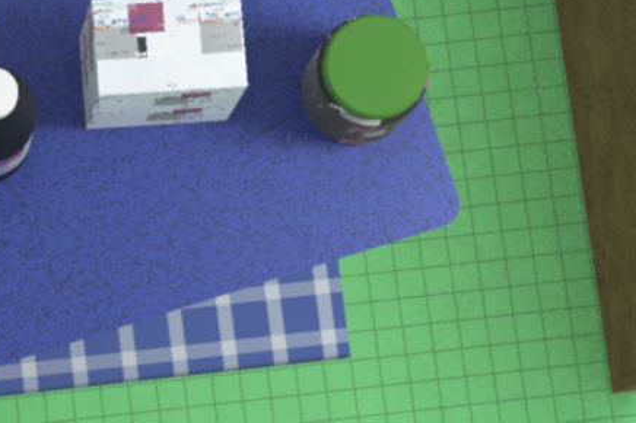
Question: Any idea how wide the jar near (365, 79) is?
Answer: 0.07m

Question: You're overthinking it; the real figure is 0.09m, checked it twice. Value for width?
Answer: 0.09m

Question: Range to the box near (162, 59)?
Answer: 3.11m

